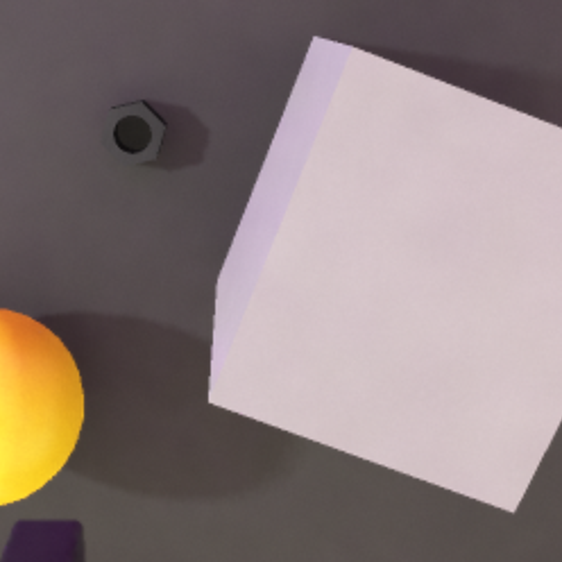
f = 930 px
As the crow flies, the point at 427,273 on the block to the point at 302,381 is 1 inch.
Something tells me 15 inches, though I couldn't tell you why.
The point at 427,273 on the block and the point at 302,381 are 1 inch apart.
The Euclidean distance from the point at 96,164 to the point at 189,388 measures 2 inches.
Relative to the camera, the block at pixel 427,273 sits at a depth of 6 inches.
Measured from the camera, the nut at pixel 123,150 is 8 inches away.
